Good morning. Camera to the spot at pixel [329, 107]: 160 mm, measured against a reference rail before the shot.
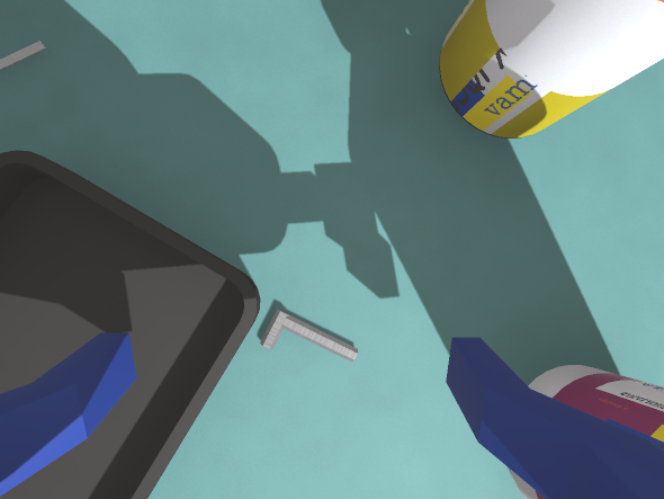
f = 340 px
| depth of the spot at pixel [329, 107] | 160 mm |
